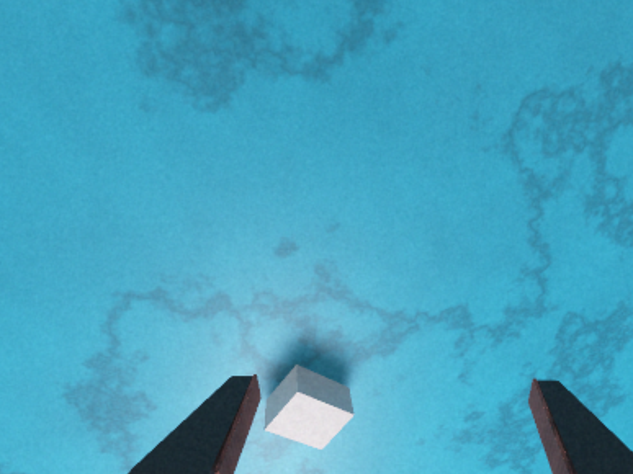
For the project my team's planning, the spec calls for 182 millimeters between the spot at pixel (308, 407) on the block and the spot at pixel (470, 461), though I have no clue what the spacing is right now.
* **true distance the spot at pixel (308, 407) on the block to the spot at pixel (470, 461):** 148 millimeters
